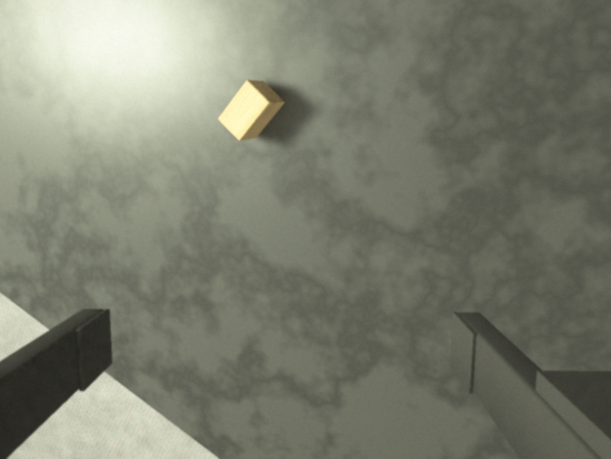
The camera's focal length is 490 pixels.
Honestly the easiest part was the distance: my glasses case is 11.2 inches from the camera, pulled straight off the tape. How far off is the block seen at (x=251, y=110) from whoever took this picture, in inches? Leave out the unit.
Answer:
13.3
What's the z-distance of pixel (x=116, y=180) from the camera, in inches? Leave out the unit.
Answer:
16.7
